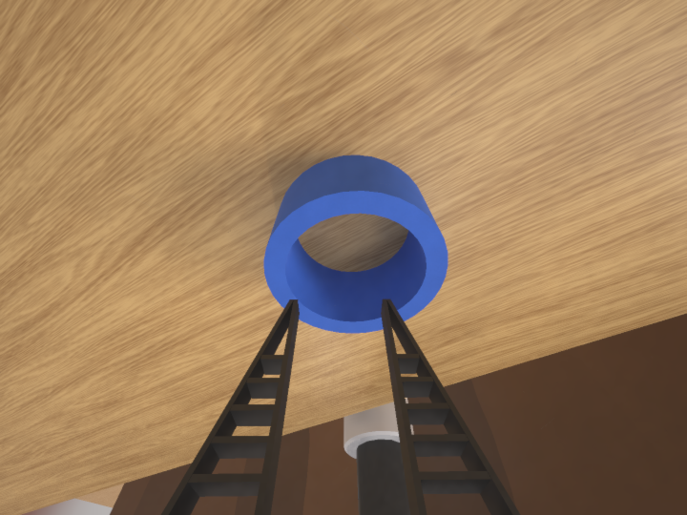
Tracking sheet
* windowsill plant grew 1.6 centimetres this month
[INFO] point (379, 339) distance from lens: 27.1 centimetres
